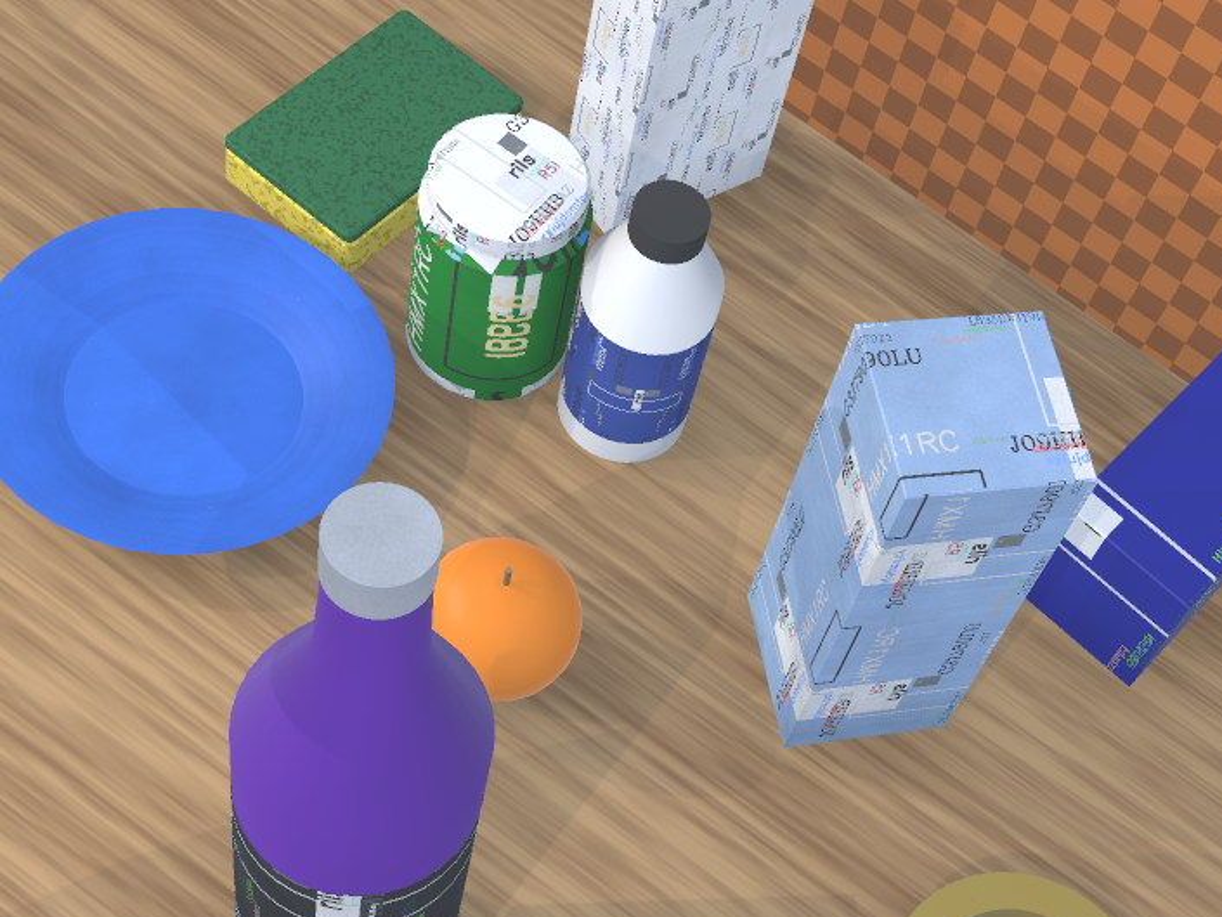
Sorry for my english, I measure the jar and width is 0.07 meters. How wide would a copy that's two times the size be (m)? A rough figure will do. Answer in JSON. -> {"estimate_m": 0.14}
